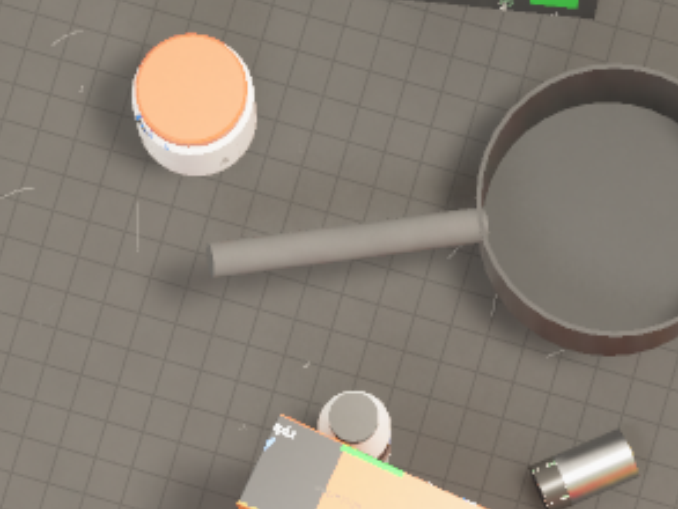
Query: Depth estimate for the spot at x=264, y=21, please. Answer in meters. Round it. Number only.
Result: 3.1
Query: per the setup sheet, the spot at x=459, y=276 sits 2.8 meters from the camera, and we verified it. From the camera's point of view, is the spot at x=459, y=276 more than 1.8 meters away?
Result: yes
